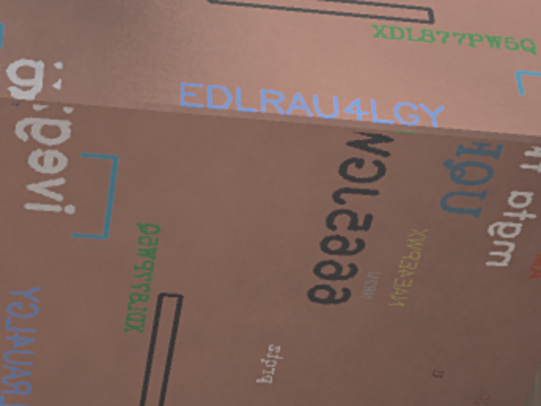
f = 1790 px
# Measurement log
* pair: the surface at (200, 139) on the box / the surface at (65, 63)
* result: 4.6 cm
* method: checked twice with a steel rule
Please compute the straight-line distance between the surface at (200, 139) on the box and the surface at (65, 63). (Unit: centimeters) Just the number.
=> 4.6
